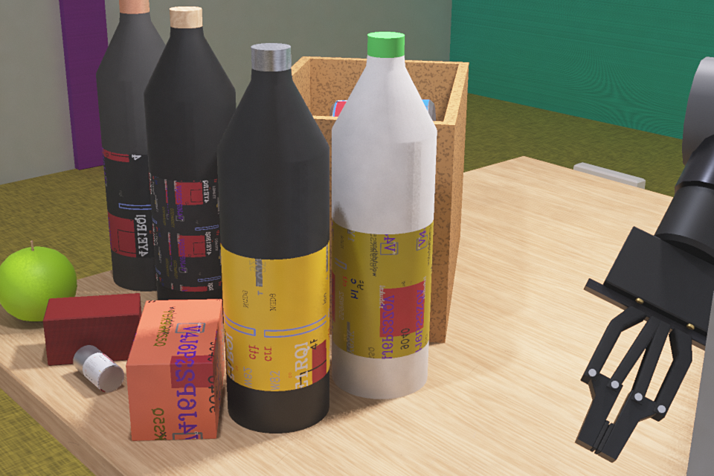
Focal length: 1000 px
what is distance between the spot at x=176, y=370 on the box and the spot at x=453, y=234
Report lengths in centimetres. My estimate is 35.1 centimeters.
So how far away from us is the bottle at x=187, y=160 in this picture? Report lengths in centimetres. Looks like 94.2 centimeters.
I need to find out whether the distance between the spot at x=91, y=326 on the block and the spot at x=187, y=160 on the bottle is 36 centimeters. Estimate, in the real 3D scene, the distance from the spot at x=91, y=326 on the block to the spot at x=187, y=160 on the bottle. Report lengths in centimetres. My estimate is 17.8 centimeters.
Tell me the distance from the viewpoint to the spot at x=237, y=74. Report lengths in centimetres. Its depth is about 448.2 centimeters.
